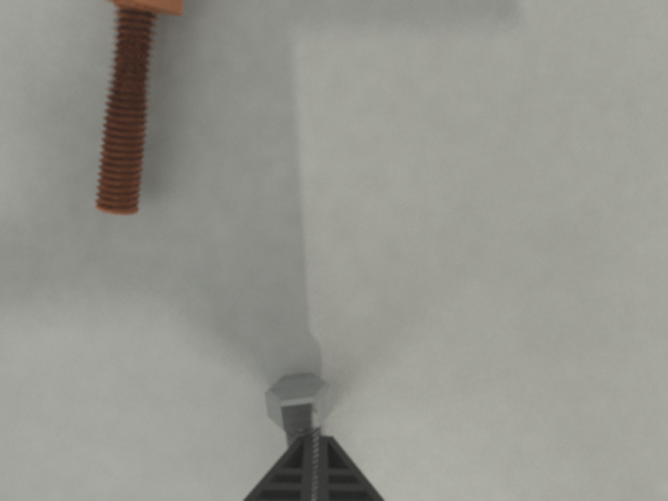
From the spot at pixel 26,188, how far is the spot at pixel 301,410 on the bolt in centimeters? 7.1 cm.
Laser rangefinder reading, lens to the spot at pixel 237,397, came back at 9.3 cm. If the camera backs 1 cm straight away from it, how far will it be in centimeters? 10.3 cm.
